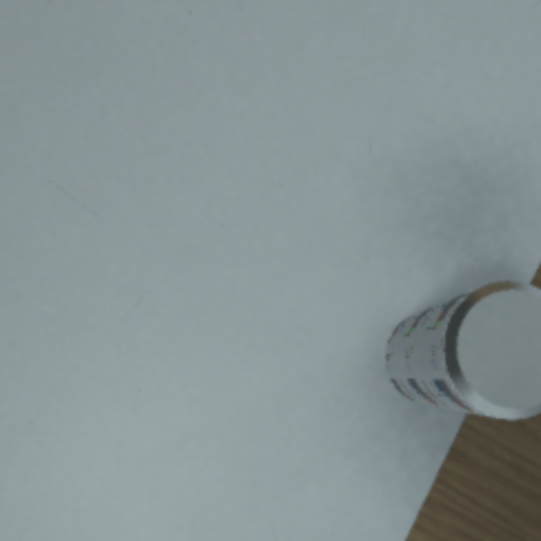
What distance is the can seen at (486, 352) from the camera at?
23.1 cm
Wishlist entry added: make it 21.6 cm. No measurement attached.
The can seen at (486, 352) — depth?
23.1 cm
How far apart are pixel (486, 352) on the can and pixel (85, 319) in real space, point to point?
22.7 cm
